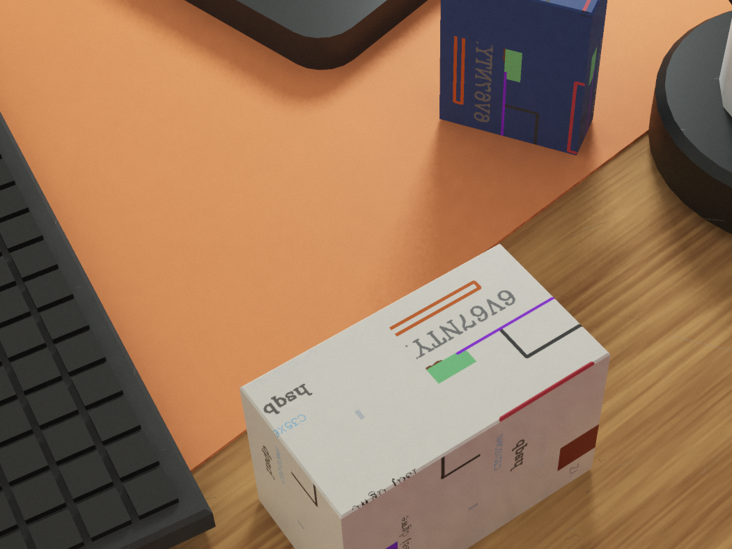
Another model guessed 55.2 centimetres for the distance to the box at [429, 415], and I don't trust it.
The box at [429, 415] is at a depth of 49.1 centimetres.
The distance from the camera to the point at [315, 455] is 48.2 centimetres.
